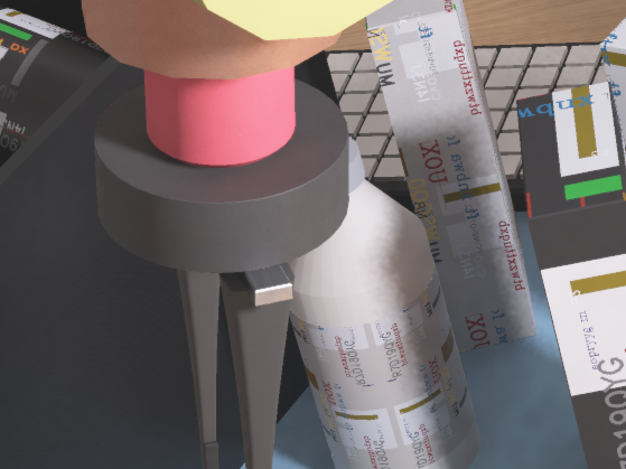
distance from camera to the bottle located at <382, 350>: 148.7 cm
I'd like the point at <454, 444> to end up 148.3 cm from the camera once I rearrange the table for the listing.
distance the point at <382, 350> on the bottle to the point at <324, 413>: 5.5 cm
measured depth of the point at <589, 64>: 175.4 cm
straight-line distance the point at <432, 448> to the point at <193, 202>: 47.2 cm
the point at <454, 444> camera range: 152.9 cm
